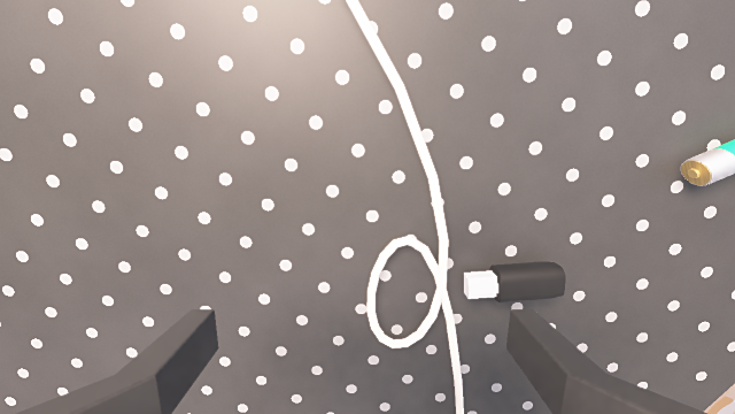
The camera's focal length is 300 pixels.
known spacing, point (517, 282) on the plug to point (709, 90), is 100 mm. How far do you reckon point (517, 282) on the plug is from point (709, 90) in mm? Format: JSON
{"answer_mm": 100}
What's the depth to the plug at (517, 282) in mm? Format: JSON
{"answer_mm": 115}
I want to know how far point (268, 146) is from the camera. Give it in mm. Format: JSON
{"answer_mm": 115}
